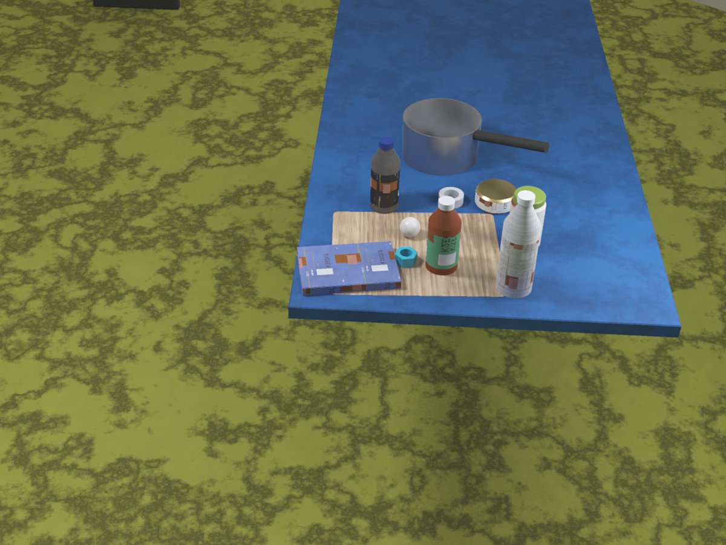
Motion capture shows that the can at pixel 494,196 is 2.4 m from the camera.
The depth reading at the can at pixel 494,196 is 2.4 m.
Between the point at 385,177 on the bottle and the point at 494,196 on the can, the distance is 0.26 m.
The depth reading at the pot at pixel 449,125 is 2.65 m.
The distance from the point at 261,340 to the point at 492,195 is 1.15 m.
